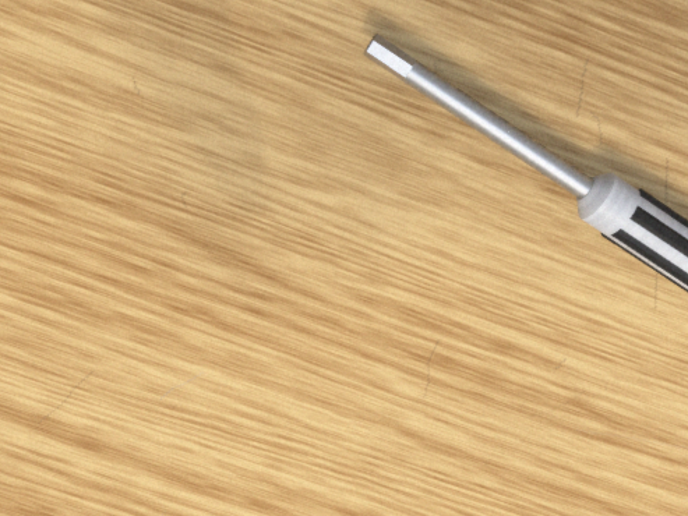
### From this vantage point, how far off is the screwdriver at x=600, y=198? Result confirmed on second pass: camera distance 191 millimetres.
That's 191 millimetres.

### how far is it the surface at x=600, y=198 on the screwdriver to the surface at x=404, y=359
It comes to 69 millimetres.

